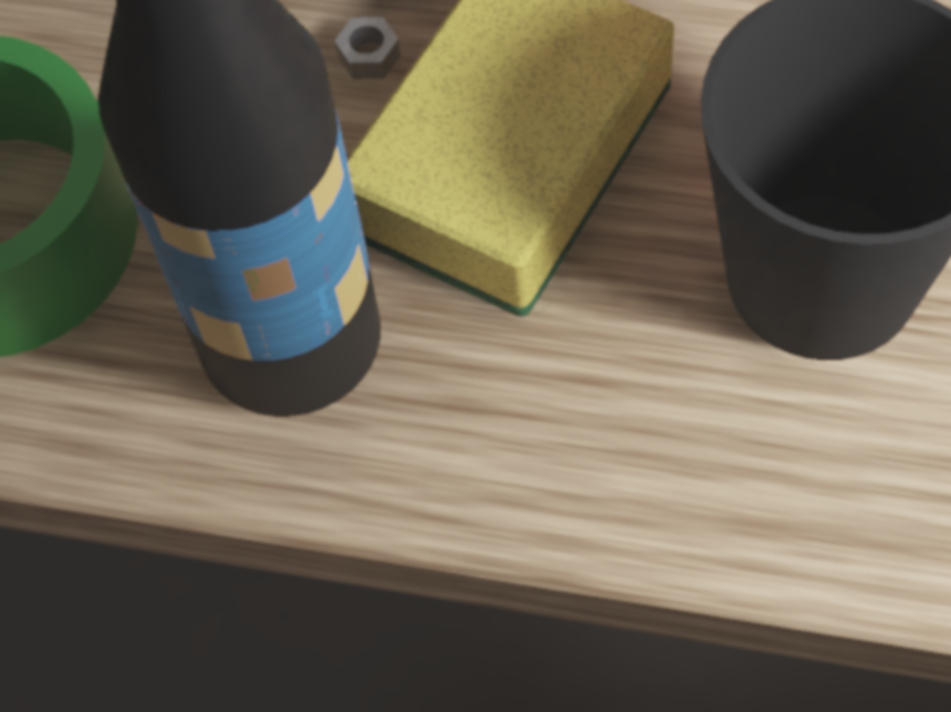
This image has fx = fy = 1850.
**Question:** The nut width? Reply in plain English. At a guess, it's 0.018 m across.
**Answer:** Approximately 0.021 m.

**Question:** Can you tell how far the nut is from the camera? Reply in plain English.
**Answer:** That's 0.654 m.

